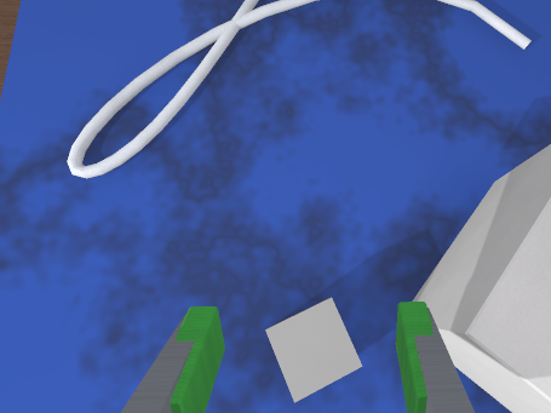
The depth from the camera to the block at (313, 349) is 176 millimeters.
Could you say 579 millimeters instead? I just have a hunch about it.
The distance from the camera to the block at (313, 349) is 176 millimeters.
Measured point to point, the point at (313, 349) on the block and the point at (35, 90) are 212 millimeters apart.
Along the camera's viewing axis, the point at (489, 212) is 178 millimeters out.
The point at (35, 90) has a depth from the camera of 254 millimeters.
